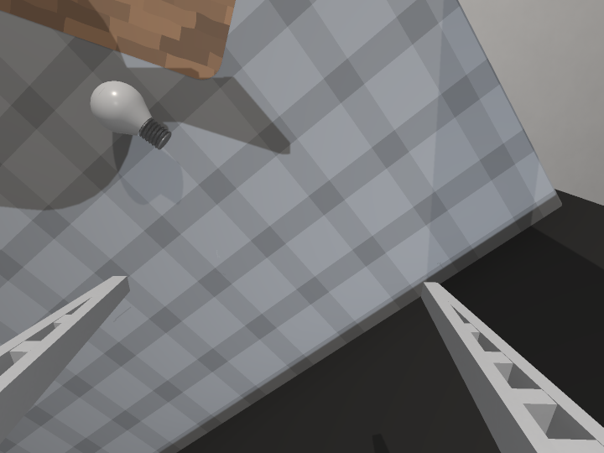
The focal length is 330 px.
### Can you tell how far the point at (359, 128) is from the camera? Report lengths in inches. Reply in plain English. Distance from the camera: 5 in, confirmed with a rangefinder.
That's 5 in.

